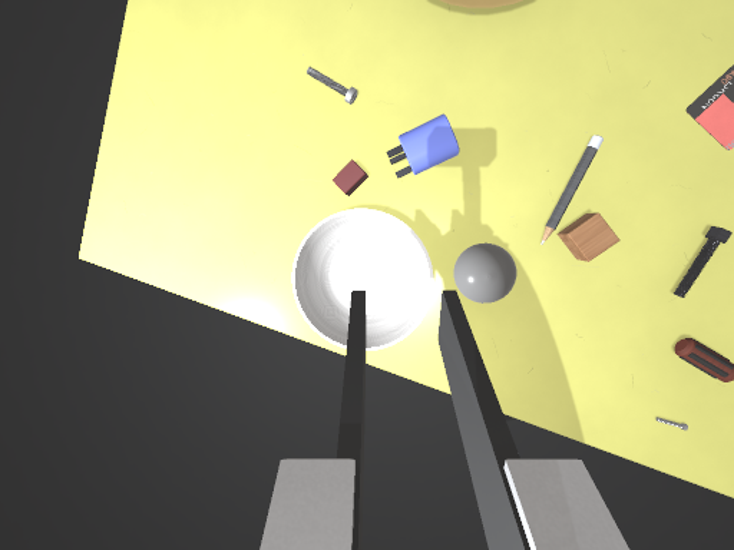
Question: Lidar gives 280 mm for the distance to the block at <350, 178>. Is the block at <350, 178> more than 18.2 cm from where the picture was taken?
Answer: Yes.

